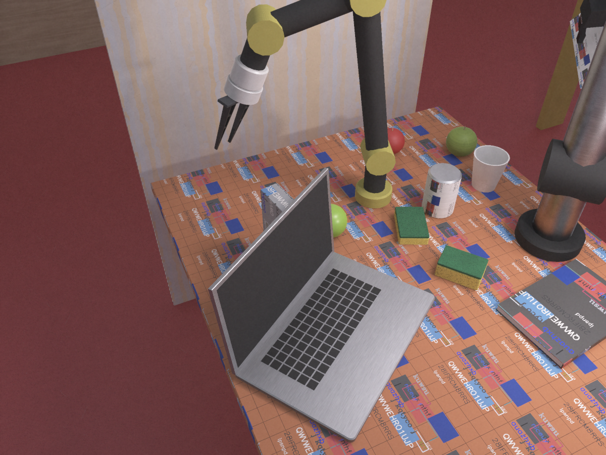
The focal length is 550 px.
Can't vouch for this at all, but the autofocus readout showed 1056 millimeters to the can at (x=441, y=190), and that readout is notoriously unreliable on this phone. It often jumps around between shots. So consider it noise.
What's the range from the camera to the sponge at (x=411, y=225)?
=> The sponge at (x=411, y=225) sits about 1228 millimeters away.
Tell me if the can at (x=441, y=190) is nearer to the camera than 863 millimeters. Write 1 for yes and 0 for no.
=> 0
